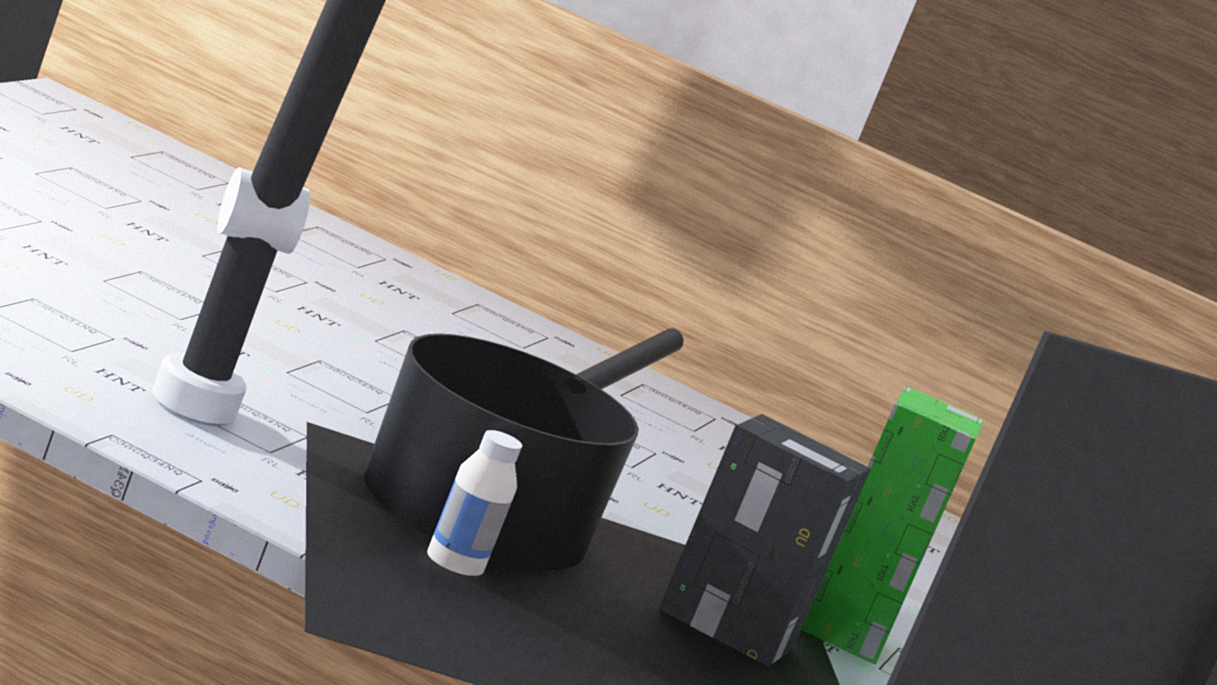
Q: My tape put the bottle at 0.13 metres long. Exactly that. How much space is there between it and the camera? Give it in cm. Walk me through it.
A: Real size = 13.0 cm (as stated)
Edges: (451, 570), (505, 434)
Apparent size = sqrt((505 - 451)^2 + (570 - 434)^2) = 146 px
Focal length: about 2870 px
Distance = focal length * real size / apparent size = 2870 * 13.0 / 146 = 255.5 cm
